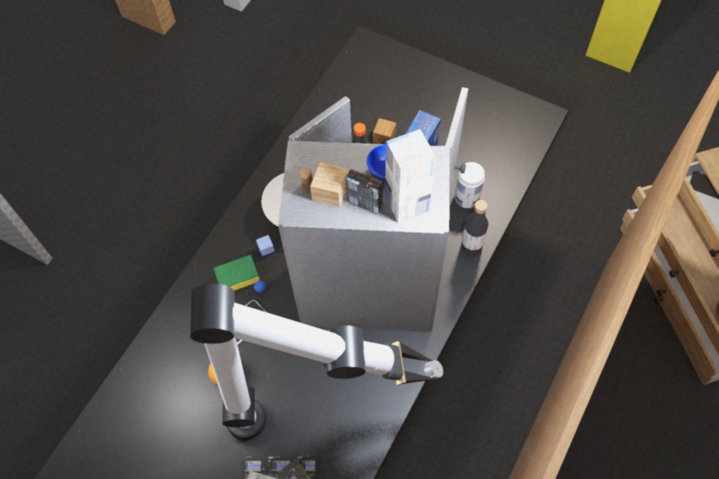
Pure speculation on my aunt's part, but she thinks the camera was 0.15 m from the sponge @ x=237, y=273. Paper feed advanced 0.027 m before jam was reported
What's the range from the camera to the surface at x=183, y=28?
3.63 m
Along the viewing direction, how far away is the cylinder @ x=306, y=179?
1.64 m
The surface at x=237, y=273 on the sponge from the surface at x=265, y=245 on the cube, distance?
0.11 m
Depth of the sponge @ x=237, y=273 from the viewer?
2.17 m
